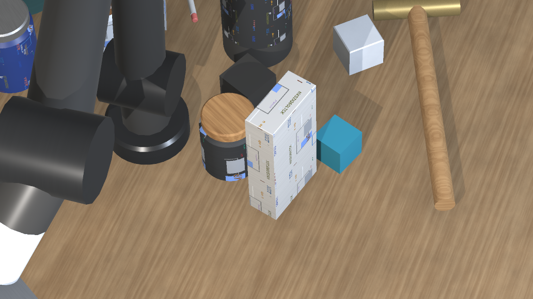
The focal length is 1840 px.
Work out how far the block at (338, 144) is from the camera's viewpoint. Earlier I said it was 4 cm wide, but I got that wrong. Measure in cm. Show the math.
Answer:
Physical size ~ 5.7 cm
Endpoints: (318, 131), (356, 156)
Size in pixels = sqrt((356 - 318)**2 + (156 - 131)**2) = 45 px
Depth = focal length * physical size / size in pixels = 1840 * 5.7 / 45 = 233.1 cm
